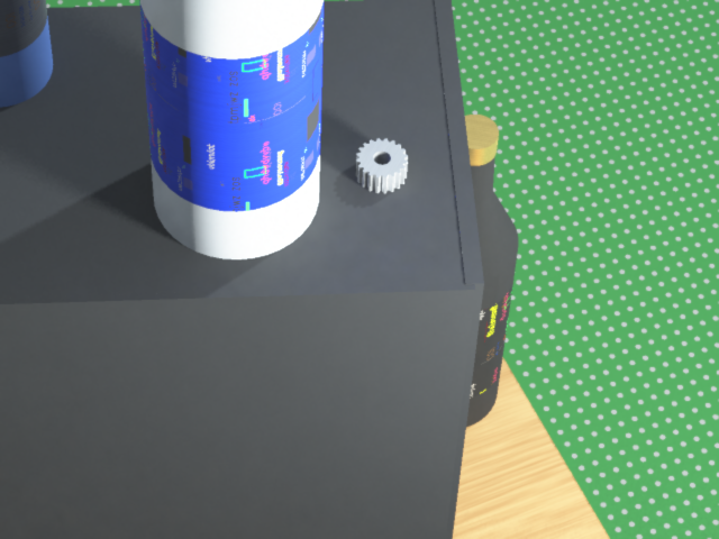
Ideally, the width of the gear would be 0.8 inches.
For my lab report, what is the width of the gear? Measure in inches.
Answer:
1.1 inches
